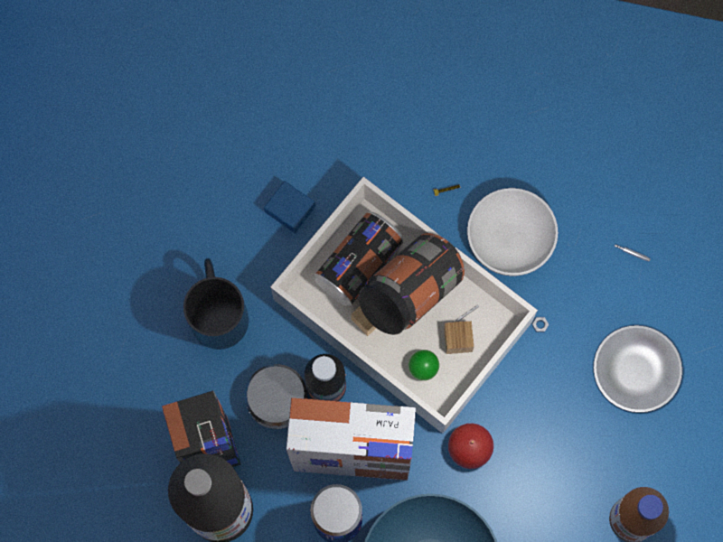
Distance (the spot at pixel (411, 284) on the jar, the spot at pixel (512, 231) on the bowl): 0.22 meters
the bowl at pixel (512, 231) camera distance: 2.33 meters
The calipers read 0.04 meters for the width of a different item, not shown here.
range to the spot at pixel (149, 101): 2.39 meters
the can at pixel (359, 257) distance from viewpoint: 2.26 meters
